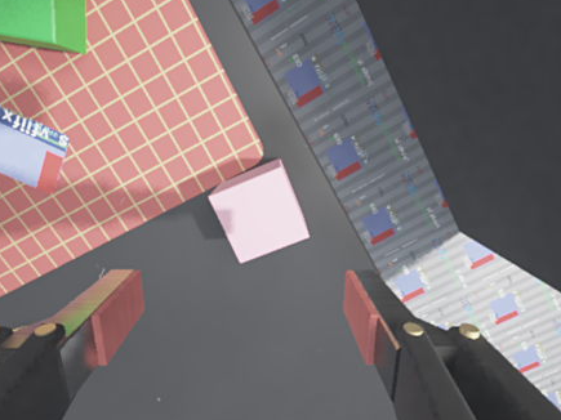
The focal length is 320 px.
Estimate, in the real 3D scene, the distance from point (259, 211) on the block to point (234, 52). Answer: ~12.6 centimetres
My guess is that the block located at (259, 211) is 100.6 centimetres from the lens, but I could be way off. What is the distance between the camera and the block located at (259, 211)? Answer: ~22.5 centimetres
